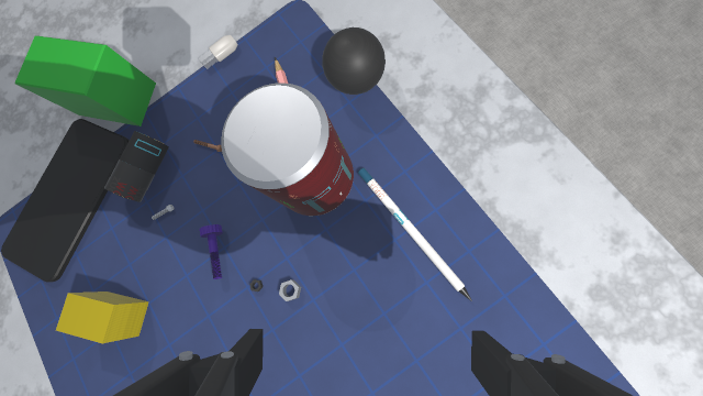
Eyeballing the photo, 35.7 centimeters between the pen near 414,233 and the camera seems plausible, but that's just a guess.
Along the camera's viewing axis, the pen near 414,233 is 30.9 centimeters out.
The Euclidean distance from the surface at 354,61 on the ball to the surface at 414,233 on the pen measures 15.2 centimeters.
